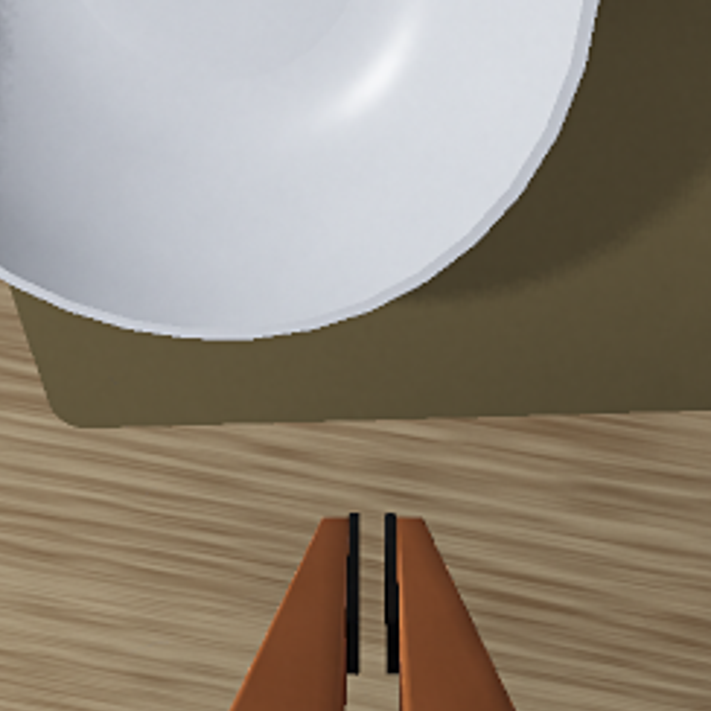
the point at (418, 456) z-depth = 34.9 centimeters
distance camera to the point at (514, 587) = 37.3 centimeters
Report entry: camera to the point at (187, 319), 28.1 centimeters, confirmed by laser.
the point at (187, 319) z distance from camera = 28.1 centimeters
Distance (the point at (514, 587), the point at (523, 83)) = 18.5 centimeters
